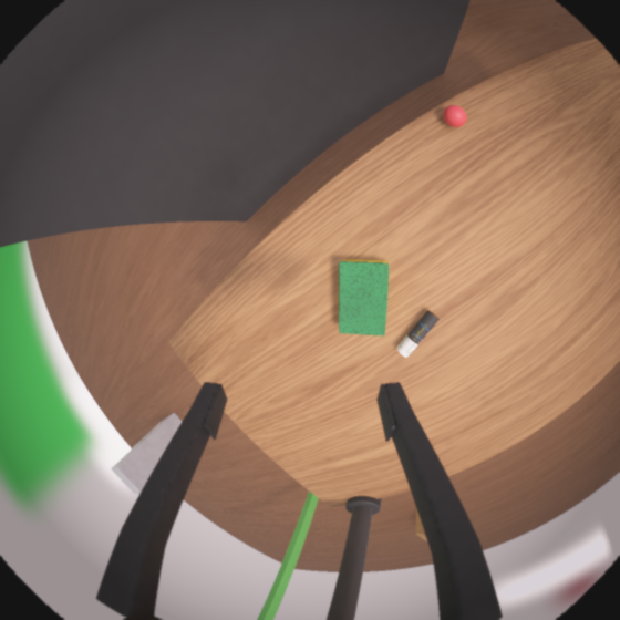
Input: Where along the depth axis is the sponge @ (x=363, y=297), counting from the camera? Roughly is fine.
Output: 0.3m.
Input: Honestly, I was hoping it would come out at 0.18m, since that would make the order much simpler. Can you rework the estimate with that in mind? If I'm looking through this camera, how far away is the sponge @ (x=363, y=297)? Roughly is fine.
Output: 0.3m.
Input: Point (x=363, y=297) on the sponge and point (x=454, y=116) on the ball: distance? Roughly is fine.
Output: 0.27m.
